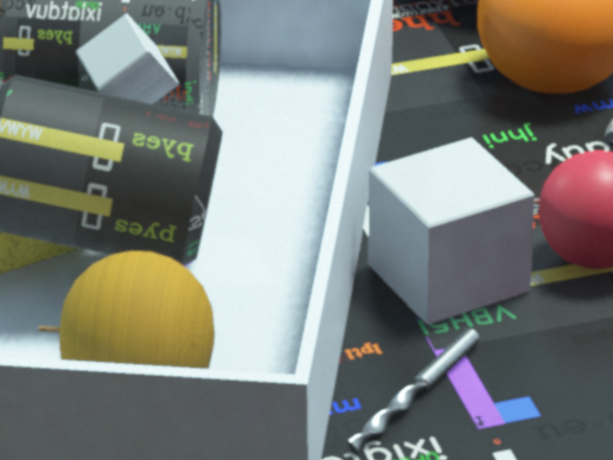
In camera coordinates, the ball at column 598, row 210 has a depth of 1319 mm.
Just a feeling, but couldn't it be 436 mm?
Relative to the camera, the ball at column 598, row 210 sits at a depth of 1319 mm.
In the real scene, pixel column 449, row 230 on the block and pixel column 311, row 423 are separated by 151 mm, point to point.
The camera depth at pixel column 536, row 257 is 1365 mm.
